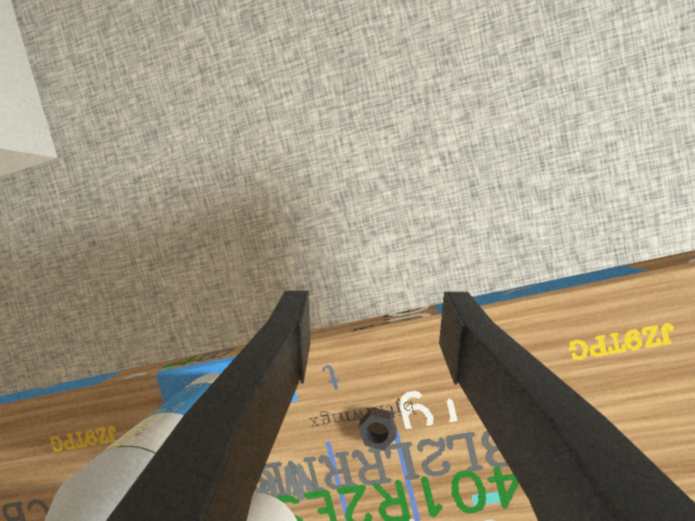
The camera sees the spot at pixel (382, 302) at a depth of 1.05 metres.
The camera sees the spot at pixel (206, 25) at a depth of 1.039 metres.
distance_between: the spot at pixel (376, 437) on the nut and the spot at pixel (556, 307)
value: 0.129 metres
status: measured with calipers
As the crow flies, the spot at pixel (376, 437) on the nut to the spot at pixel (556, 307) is 0.129 metres.
